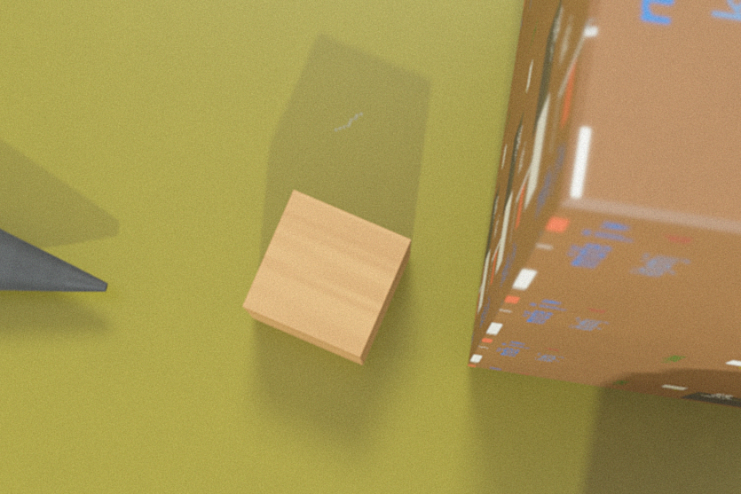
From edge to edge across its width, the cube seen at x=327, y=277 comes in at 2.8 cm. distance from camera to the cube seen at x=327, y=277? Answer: It's 36.5 cm away.
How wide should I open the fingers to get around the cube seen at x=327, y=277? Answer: 2.8 cm wide.
